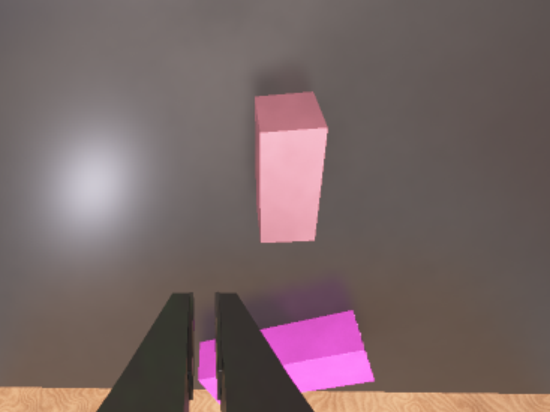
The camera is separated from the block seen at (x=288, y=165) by 24.7 centimetres.
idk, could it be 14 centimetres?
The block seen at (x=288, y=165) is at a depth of 24.7 centimetres.
